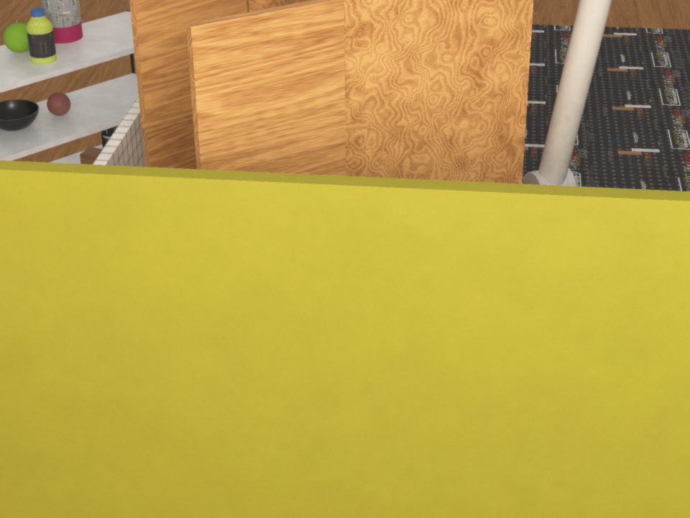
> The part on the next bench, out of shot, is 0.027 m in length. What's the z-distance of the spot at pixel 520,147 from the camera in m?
1.78
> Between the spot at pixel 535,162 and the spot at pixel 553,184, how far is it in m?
0.42
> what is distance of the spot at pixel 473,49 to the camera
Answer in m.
1.68
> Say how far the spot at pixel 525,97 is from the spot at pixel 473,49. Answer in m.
0.11
